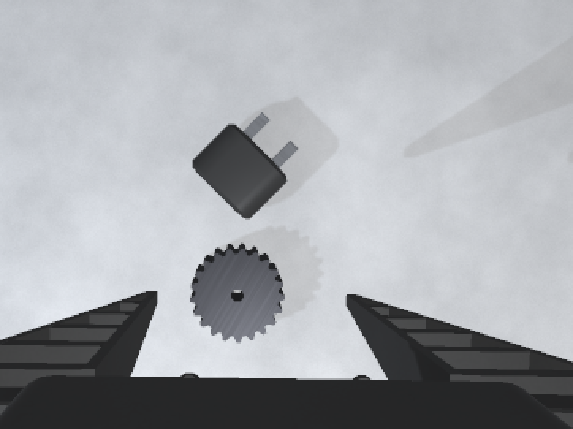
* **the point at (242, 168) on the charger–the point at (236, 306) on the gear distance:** 7.6 cm
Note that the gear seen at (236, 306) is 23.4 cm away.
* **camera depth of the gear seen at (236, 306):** 23.4 cm
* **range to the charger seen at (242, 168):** 21.8 cm
